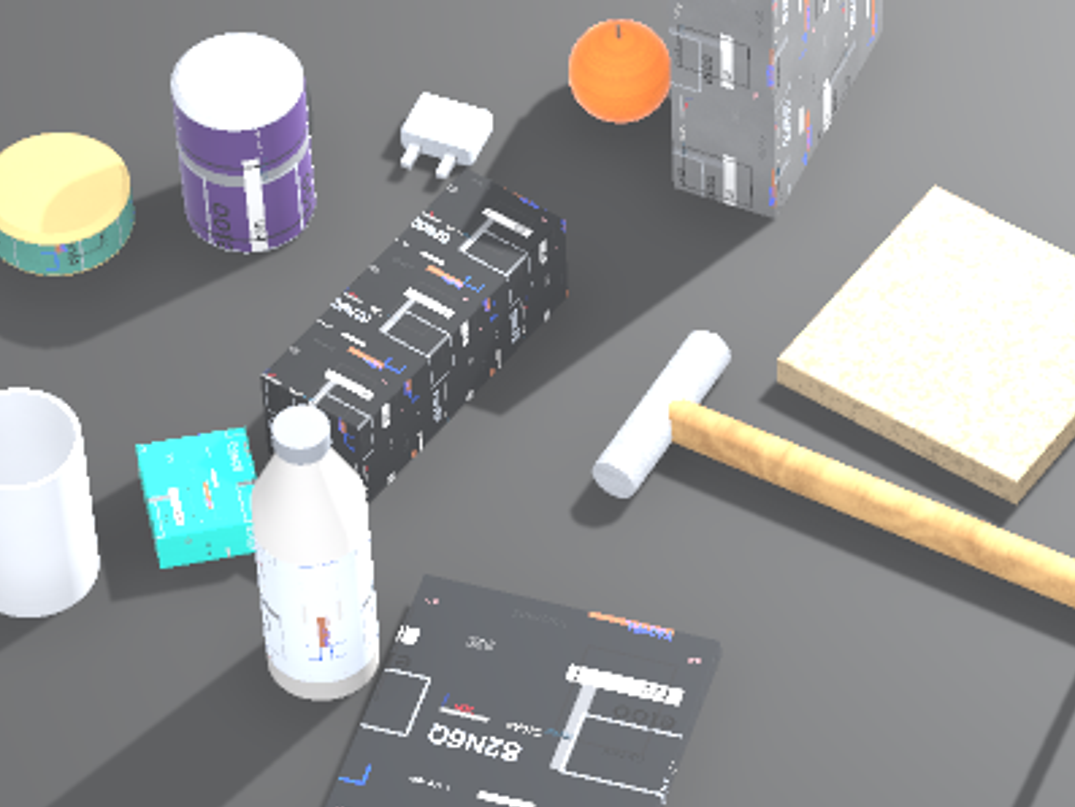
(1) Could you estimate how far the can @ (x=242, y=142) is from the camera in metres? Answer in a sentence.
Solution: I'd say 3.9 meters.
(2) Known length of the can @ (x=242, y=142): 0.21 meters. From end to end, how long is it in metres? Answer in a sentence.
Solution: It's 0.21 meters long.
